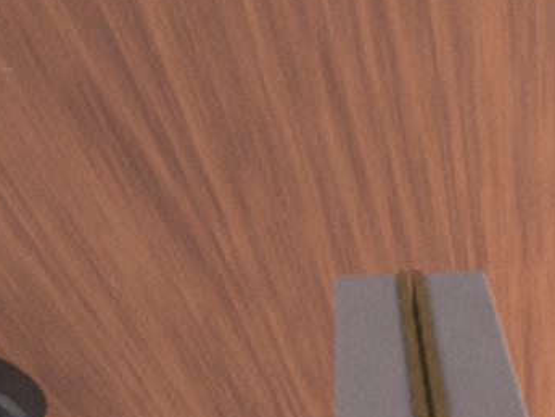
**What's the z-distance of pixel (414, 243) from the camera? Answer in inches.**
About 10.5 inches

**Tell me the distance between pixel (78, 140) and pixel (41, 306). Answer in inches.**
About 4.2 inches

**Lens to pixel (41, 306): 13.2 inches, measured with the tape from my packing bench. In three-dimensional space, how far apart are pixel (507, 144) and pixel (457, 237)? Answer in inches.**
About 2.2 inches

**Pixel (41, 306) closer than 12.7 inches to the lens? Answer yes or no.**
No

